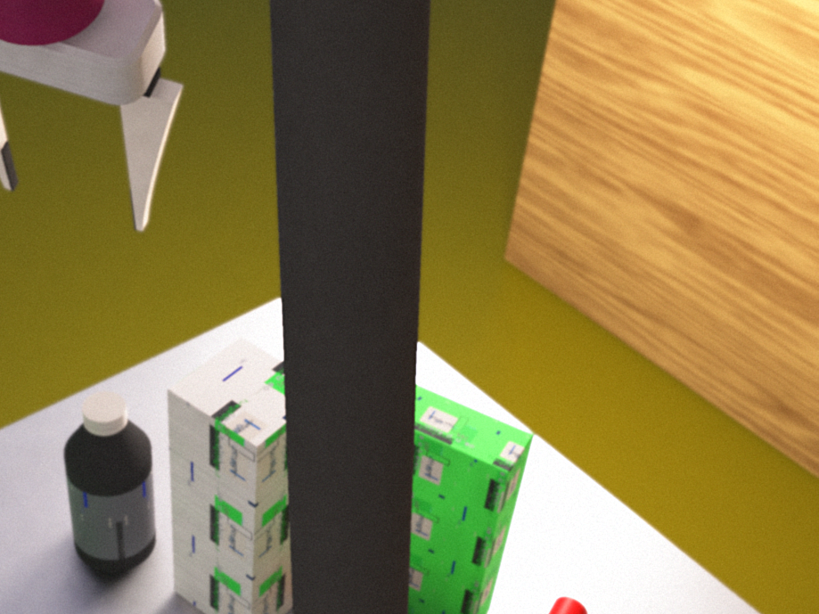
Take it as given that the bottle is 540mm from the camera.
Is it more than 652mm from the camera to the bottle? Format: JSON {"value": false}
